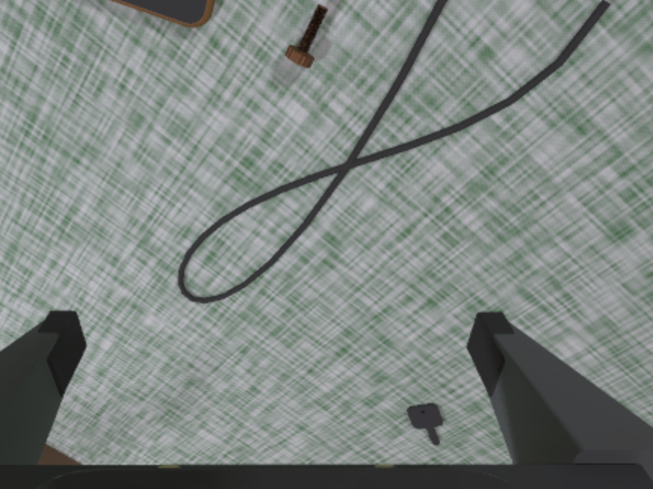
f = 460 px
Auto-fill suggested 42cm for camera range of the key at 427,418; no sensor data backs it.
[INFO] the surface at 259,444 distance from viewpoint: 39.7cm
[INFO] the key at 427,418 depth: 35.5cm
